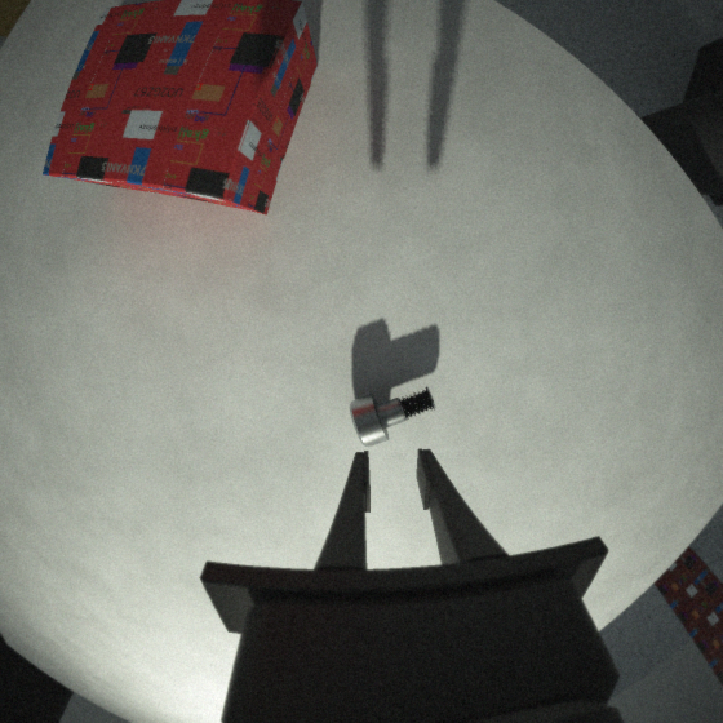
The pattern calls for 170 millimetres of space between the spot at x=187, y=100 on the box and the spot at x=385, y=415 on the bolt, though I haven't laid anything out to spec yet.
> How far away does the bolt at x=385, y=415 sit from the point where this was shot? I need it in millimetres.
160 millimetres.
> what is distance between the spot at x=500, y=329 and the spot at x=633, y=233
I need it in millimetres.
98 millimetres.
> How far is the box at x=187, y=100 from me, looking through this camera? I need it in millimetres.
87 millimetres.
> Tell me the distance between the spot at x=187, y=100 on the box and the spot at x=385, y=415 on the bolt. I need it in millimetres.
146 millimetres.
